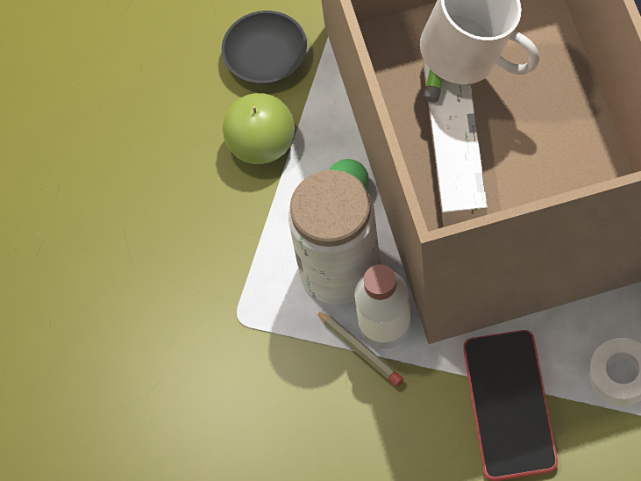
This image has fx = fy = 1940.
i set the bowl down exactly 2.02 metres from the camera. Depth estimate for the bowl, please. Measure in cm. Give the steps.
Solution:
Distance = 202.0 cm (from the question)
No estimate is needed, so the answer is 202.0 cm.
